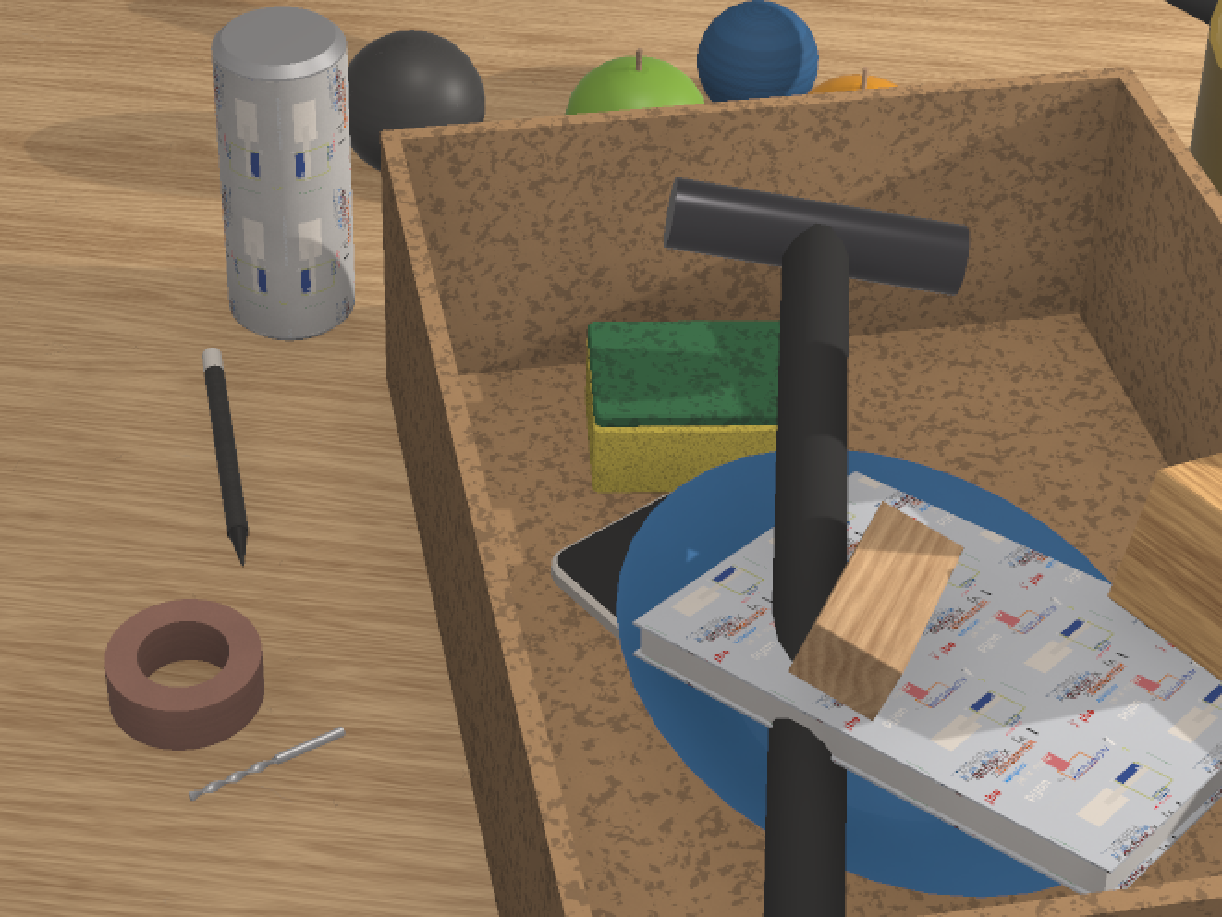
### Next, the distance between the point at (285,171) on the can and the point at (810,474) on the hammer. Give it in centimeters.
It's about 26cm.

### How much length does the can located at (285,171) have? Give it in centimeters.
That's around 14cm.

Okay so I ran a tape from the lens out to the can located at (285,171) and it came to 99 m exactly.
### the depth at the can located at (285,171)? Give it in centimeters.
About 99cm, going by the photo. Is 99 m a typo?

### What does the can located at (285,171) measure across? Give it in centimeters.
I'd say 5cm.

